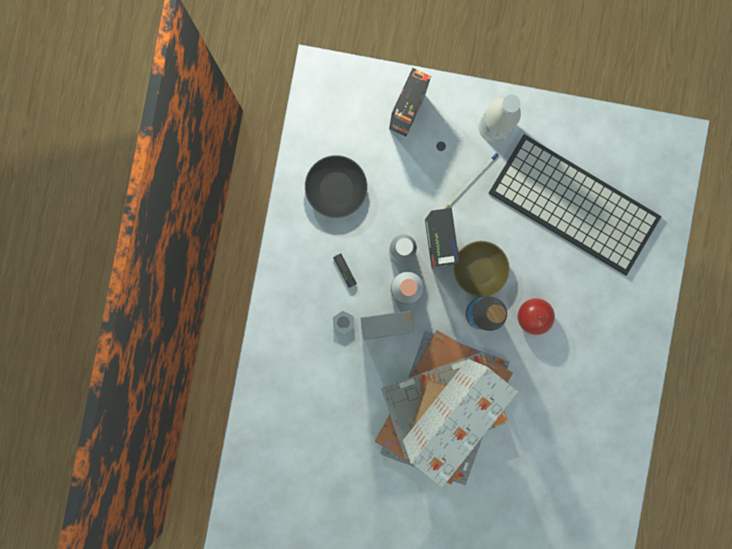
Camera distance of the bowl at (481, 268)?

7 ft

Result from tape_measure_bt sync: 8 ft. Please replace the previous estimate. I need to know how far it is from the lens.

8 ft

